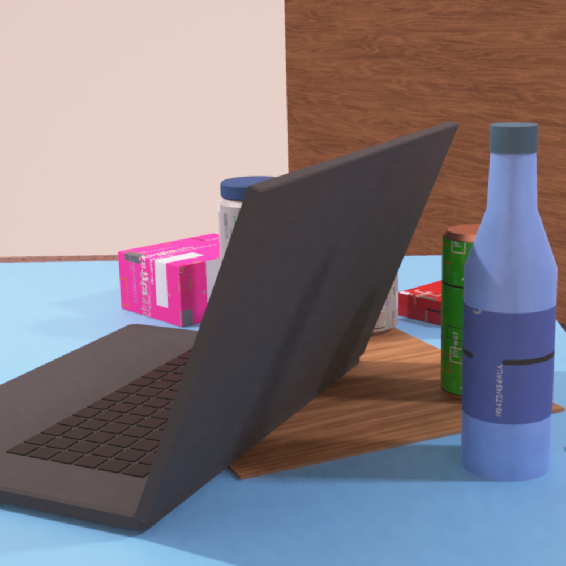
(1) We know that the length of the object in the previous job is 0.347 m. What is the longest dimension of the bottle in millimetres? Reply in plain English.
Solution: About 234 millimeters, I think.
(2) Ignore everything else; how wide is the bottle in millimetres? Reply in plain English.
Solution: About 59 millimeters across.
